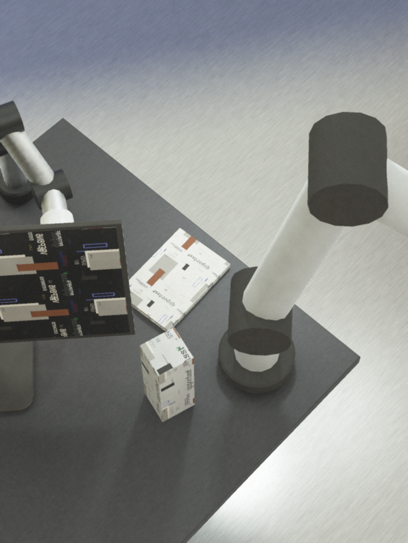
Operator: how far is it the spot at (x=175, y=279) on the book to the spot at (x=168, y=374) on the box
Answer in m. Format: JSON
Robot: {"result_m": 0.34}
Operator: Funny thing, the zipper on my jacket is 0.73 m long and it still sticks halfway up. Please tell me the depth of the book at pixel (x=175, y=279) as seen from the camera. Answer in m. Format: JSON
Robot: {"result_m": 2.19}
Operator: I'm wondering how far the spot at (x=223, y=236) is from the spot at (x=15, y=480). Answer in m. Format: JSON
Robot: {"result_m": 1.38}
